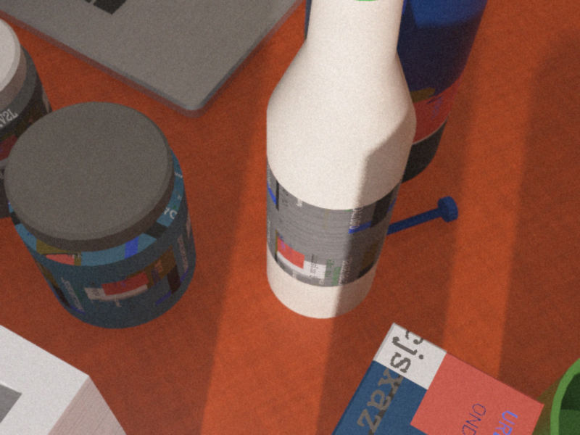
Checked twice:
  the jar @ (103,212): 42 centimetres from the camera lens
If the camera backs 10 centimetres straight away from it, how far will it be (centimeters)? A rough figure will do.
52 centimetres.
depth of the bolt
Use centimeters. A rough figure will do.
56 centimetres.
